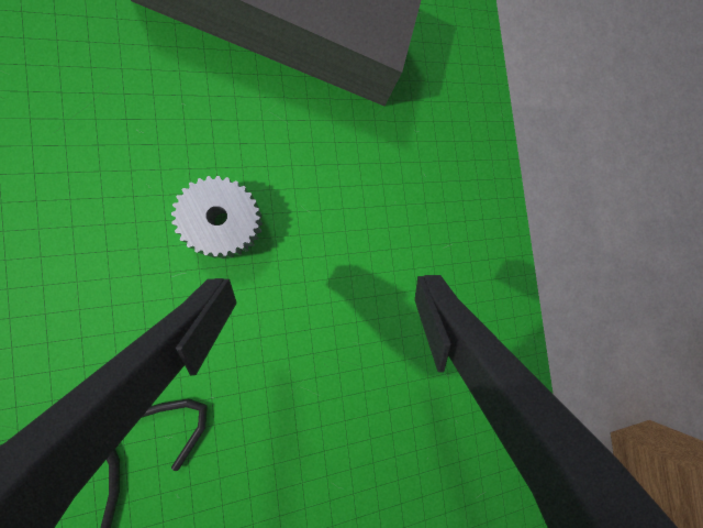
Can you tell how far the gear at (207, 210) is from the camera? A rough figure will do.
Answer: 15cm.
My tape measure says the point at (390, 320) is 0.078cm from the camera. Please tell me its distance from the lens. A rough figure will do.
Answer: 0.078cm can't be right. It looks like about 18cm.
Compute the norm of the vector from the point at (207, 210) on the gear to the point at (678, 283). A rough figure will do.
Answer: Roughly 209cm in a straight line.
